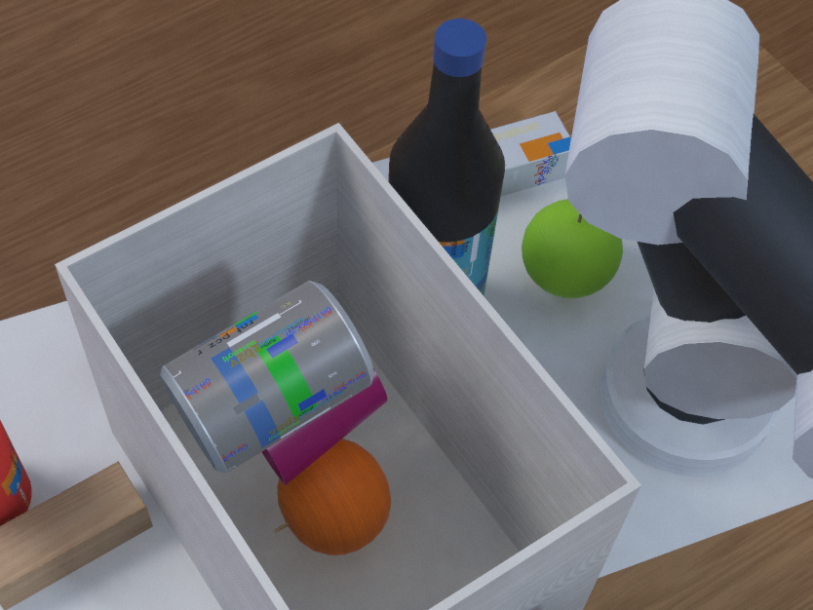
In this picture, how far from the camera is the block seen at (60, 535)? I'd estimate 880 mm.
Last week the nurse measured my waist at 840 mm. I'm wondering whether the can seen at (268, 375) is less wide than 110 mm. yes
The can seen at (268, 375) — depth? 744 mm.
